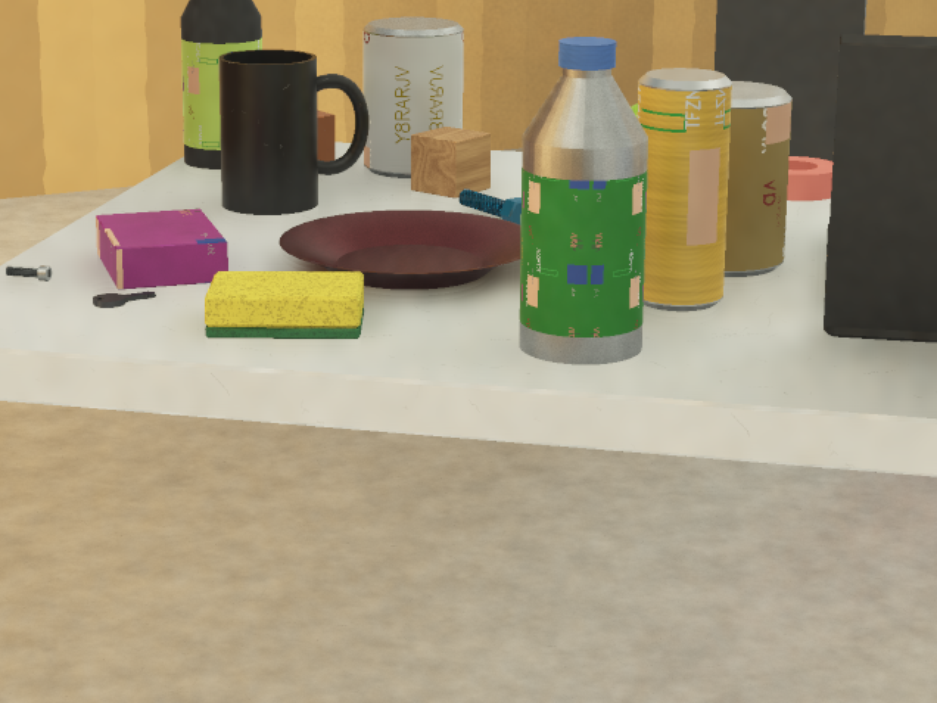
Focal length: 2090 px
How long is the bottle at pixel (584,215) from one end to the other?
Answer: 172 millimeters.
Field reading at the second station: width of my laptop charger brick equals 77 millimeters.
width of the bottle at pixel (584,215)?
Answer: 65 millimeters.
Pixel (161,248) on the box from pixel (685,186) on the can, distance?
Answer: 313 millimeters.
